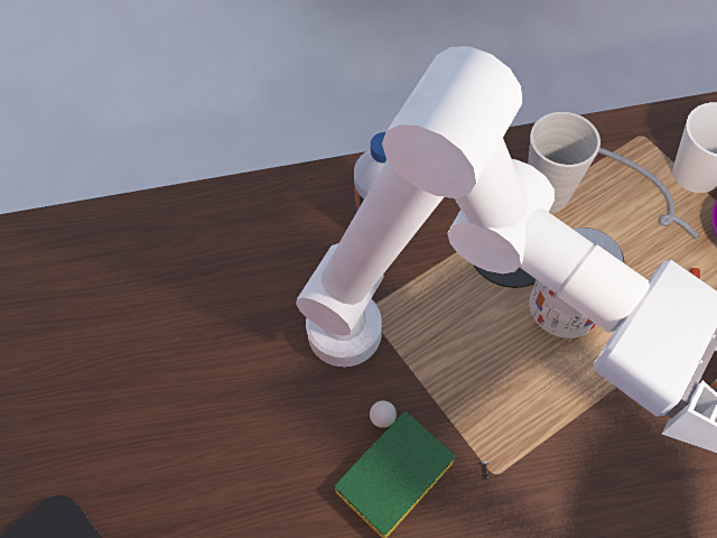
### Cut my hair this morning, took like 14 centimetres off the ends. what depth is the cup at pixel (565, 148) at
92.2 centimetres.

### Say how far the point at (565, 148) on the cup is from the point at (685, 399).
44.4 centimetres.

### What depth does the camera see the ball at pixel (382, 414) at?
80.7 centimetres.

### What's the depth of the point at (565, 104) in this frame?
206 centimetres.

